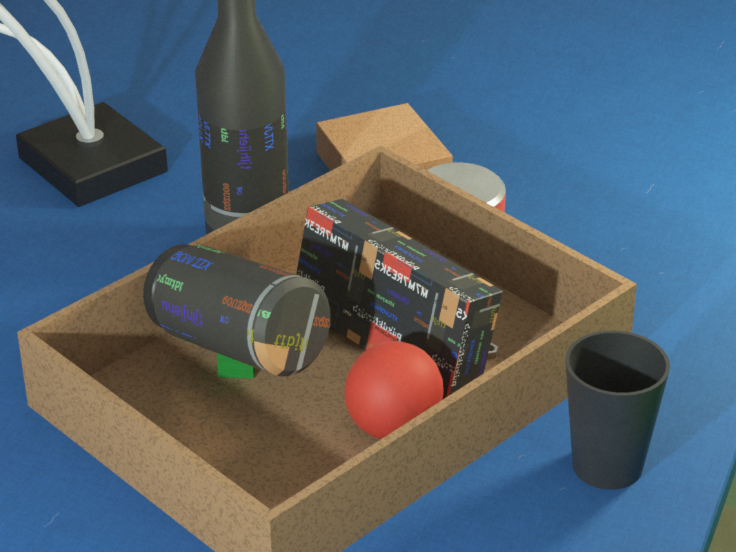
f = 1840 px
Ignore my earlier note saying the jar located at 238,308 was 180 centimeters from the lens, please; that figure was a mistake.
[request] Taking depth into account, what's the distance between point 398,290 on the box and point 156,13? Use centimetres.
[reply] 68
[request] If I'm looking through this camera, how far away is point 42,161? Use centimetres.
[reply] 175
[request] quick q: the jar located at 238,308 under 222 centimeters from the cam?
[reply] yes
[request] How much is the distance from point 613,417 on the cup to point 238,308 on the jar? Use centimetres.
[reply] 30
